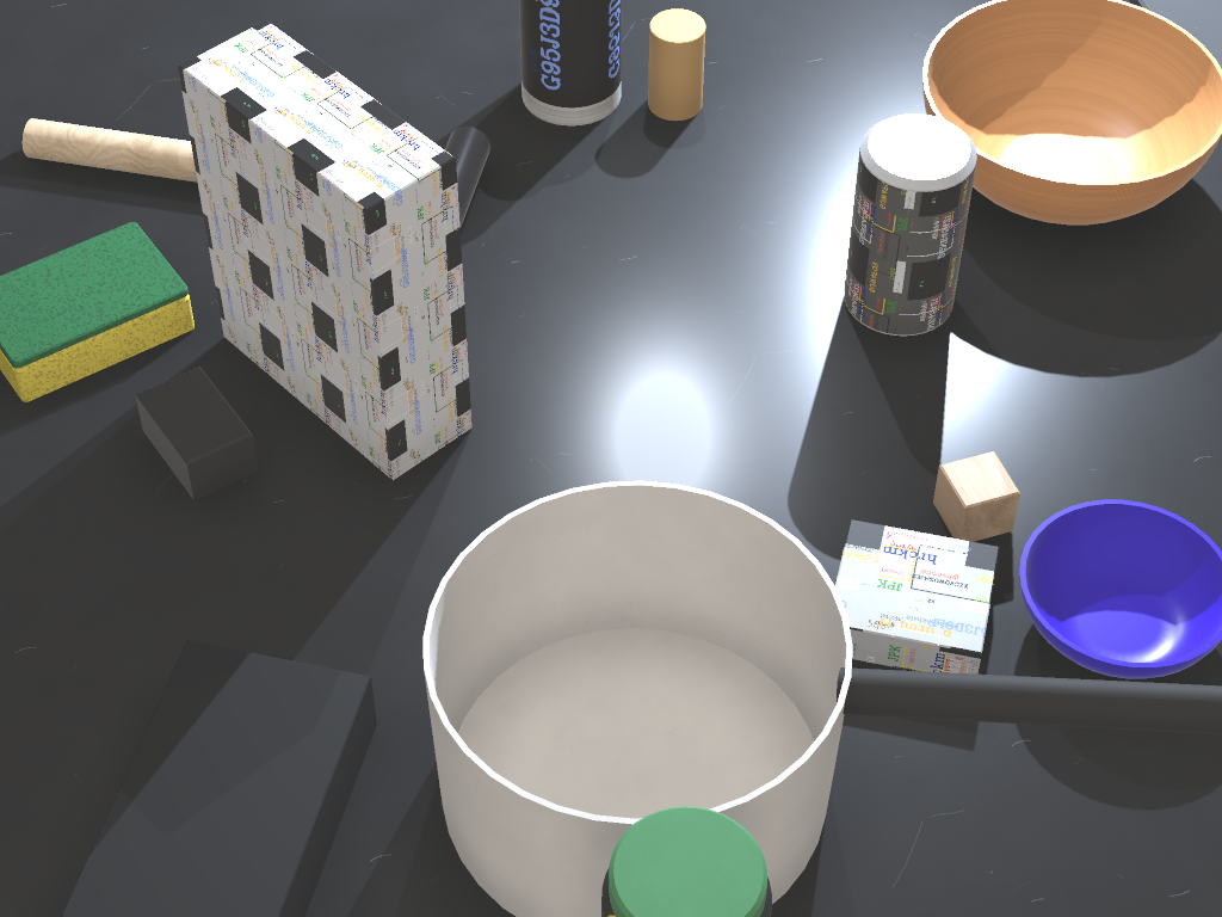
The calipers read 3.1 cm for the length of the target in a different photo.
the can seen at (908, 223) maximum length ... 13.2 cm.
